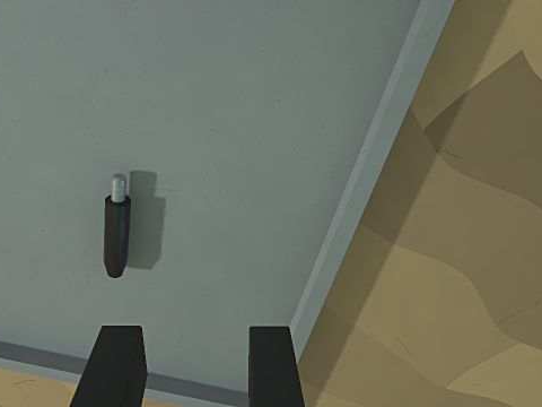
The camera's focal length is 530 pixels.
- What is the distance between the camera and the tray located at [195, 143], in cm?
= 19.9
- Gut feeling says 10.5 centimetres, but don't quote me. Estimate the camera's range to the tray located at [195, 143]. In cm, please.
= 19.9
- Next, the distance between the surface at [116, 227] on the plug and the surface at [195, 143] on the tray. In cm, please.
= 4.6
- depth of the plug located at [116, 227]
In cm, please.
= 20.5
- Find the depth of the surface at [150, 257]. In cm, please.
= 22.5
